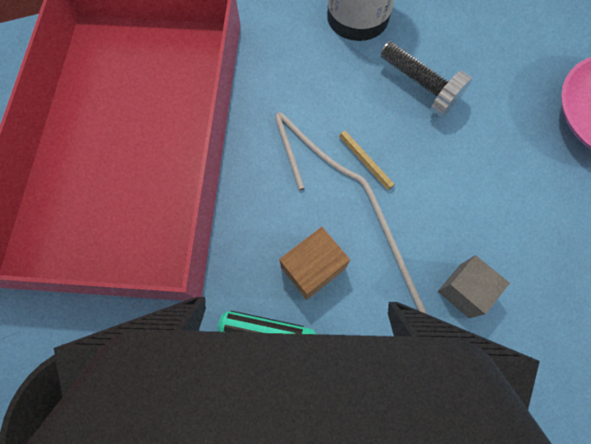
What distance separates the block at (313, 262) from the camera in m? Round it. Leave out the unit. 0.29
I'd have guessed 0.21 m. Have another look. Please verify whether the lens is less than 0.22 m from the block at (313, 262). No
